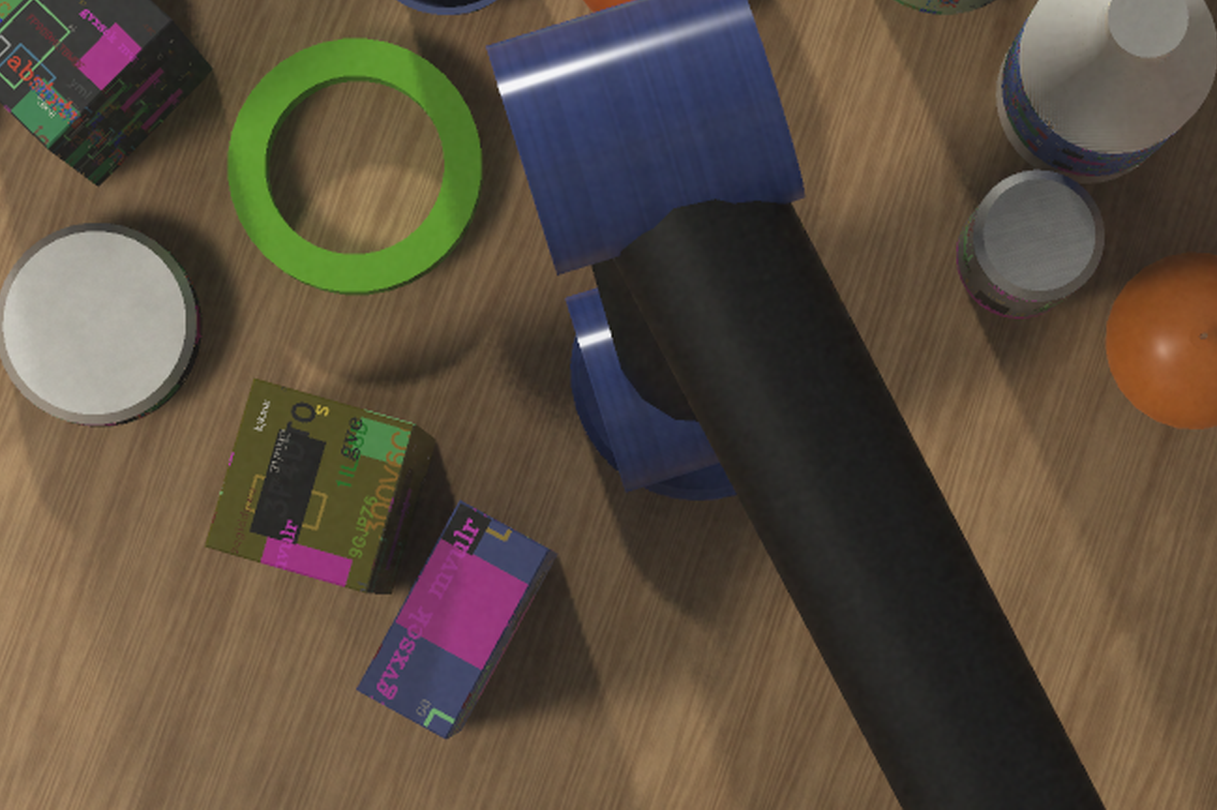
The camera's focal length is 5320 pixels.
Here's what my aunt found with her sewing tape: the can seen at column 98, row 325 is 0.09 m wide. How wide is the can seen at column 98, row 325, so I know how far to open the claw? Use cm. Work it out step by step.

Physical size = 9.0 cm (as stated)
Answer: 9.0 cm
